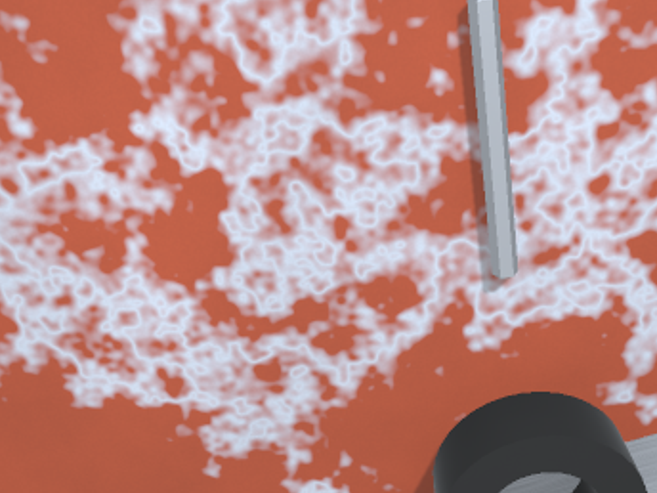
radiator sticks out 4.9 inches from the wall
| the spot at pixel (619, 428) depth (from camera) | 9 inches |
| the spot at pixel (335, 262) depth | 8.1 inches |
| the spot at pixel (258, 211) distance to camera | 7.9 inches |
